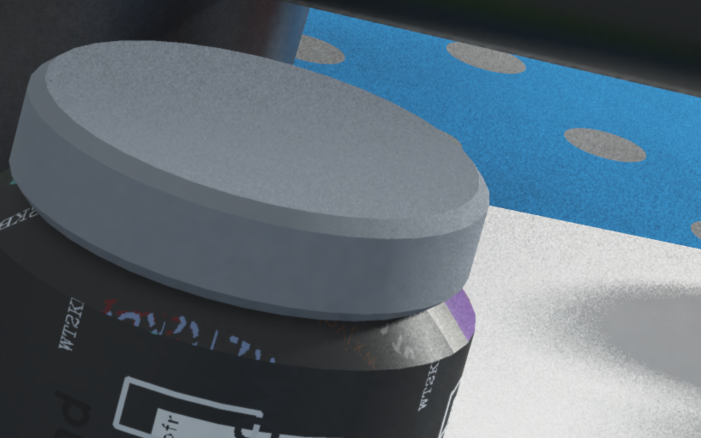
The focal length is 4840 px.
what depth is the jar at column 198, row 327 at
around 639 mm

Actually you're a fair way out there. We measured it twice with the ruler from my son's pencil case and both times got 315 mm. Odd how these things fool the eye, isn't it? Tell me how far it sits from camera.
315 mm

